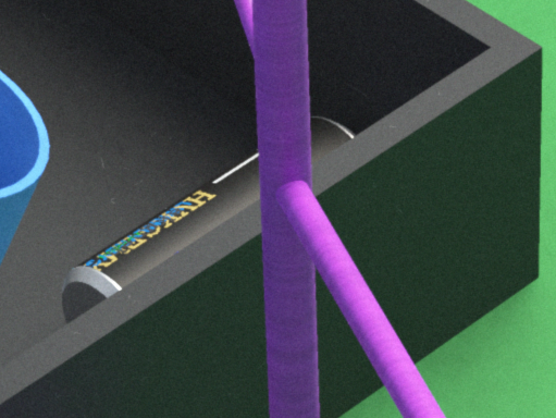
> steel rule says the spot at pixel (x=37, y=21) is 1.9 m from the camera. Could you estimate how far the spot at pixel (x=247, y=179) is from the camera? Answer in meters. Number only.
1.73
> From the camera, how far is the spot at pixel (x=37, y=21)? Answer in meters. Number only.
1.9
